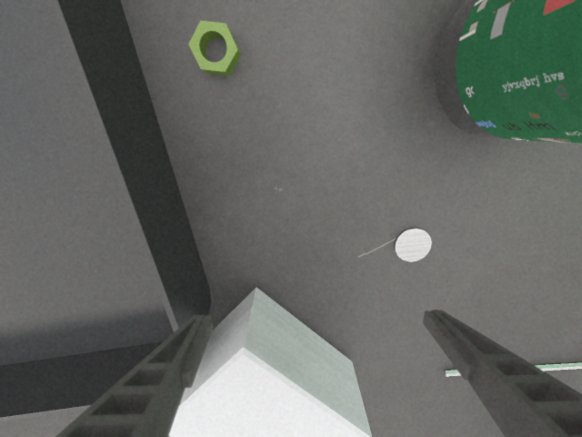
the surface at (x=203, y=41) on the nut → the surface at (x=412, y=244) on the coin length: 128 mm
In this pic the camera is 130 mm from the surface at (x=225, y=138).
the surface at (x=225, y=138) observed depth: 130 mm
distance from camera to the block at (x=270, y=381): 114 mm
